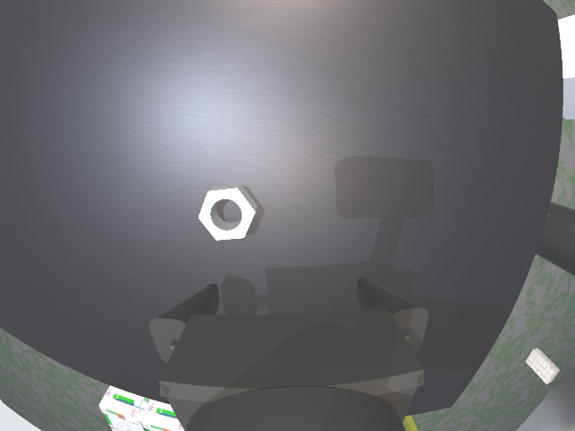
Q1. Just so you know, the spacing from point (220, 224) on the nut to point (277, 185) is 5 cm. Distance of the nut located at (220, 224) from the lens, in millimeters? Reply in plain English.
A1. Relative to the camera, the nut located at (220, 224) sits at a depth of 188 mm.

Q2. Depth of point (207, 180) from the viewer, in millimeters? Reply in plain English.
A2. Along the camera's viewing axis, point (207, 180) is 191 mm out.

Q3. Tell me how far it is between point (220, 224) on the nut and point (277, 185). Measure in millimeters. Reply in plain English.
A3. Measured point to point, point (220, 224) on the nut and point (277, 185) are 50 mm apart.

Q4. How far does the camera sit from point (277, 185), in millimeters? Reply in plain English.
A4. The camera sees point (277, 185) at a depth of 194 mm.

